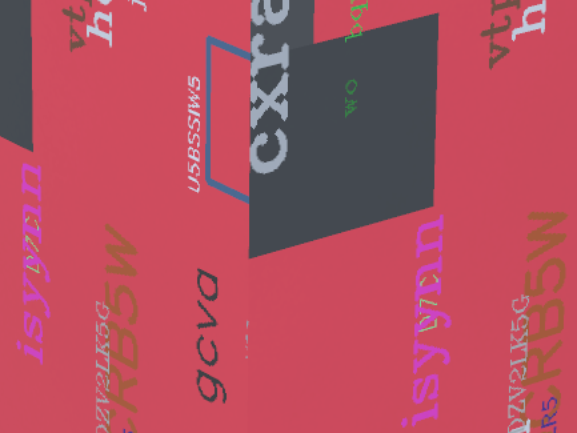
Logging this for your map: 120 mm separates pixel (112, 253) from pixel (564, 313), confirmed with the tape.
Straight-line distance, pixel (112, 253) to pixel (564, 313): 120 mm.
